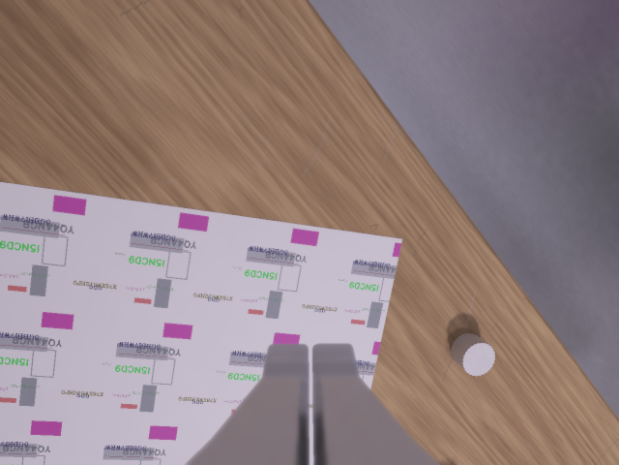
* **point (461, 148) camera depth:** 92.5 cm
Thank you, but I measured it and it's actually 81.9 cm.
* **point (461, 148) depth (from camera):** 81.9 cm
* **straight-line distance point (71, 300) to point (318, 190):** 10.6 cm
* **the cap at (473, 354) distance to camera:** 23.7 cm
